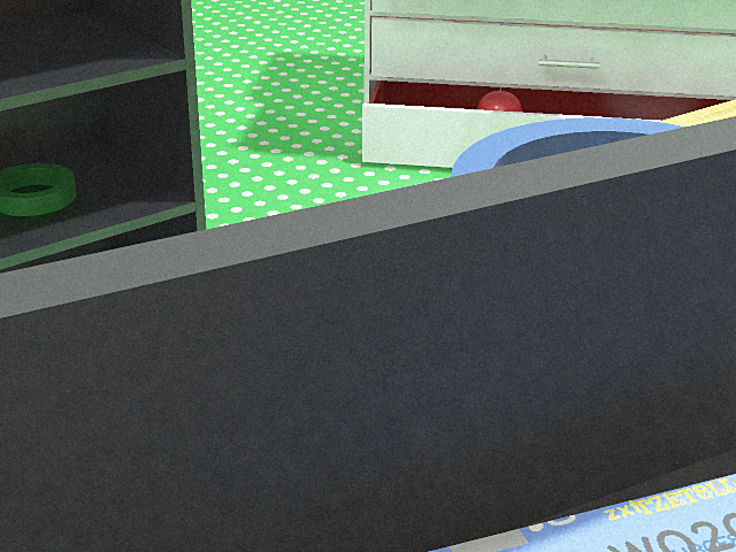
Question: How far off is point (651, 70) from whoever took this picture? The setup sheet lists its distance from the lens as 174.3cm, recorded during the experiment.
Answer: According to the information above, 174.3cm.

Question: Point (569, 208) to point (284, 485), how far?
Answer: 5.8cm

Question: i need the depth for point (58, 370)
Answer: It's 14.1cm away.

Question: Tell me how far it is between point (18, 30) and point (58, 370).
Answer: 121cm

